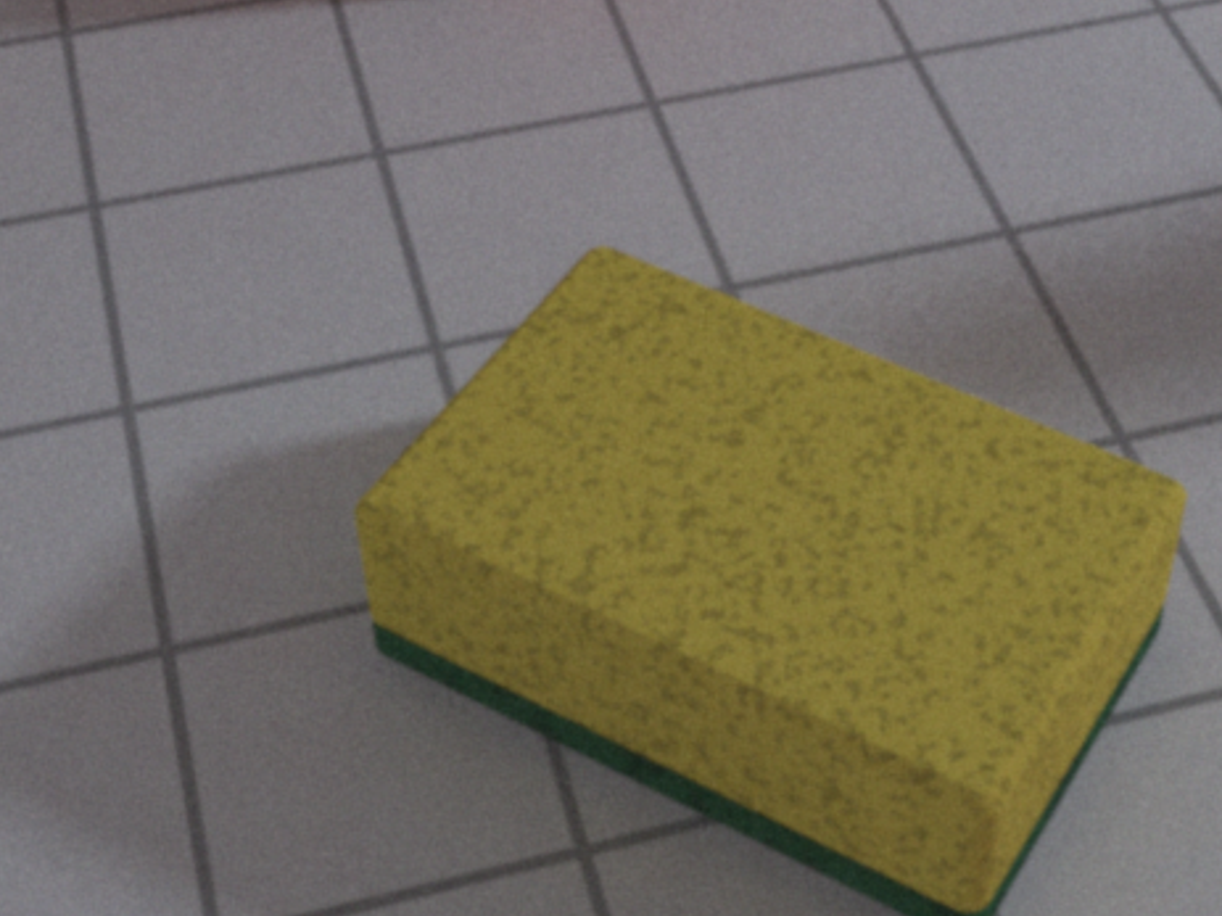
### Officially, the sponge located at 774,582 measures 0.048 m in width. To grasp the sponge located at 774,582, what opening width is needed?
0.048 m

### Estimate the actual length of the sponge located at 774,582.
Roughly 0.071 m

